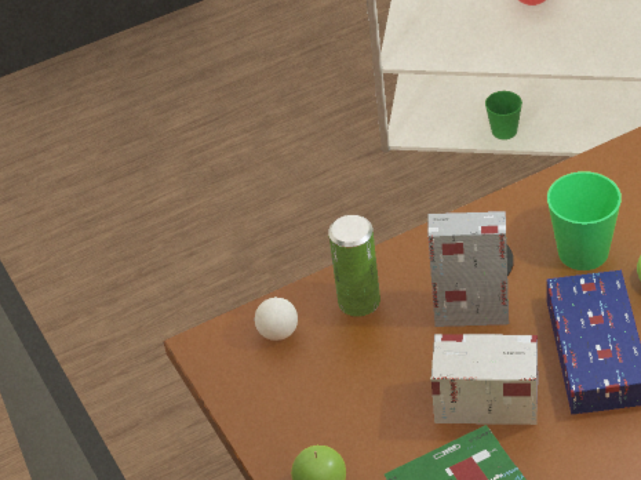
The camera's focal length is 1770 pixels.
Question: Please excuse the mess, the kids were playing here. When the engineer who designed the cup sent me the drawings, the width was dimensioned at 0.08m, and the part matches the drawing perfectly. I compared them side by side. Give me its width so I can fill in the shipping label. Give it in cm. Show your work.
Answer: Real span = 8.0 cm, as given
No estimate is needed, so the answer is 8.0 cm.
